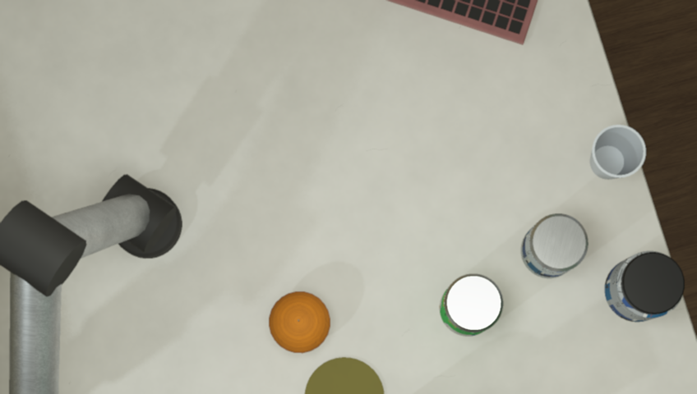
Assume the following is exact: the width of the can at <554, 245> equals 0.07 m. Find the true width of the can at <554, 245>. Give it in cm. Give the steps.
Actual size = 7.0 cm (as stated)
There's nothing to calculate: the width is 7.0 cm.
